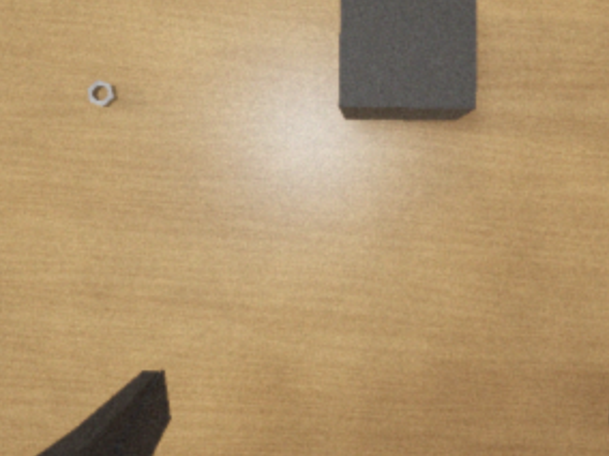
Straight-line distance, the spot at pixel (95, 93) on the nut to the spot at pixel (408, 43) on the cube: 5.4 inches.
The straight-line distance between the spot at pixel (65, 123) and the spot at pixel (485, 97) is 7.1 inches.
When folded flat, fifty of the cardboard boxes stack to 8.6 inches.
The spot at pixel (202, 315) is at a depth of 10 inches.
